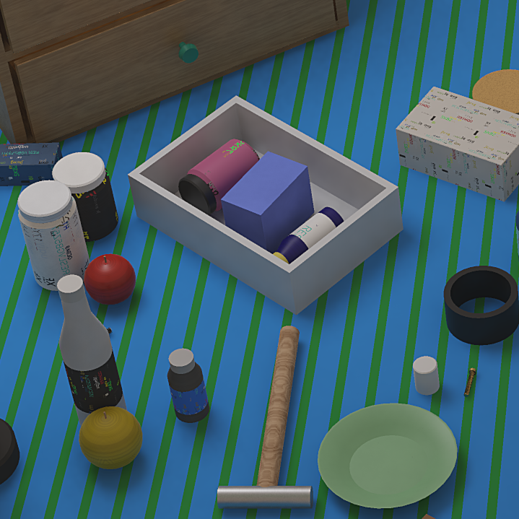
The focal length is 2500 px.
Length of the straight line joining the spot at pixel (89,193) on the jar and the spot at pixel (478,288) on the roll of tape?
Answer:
About 0.52 m
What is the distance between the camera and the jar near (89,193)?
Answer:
About 3.24 m
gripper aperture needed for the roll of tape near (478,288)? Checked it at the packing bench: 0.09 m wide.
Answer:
0.09 m
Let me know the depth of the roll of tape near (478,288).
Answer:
About 3.09 m
